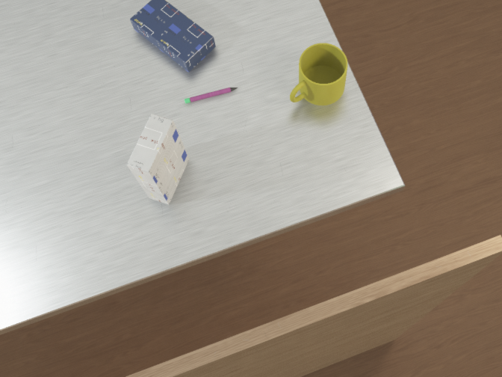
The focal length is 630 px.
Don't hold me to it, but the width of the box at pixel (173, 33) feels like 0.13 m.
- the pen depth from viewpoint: 1.22 m.
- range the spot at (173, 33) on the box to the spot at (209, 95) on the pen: 0.15 m.
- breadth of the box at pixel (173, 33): 0.08 m.
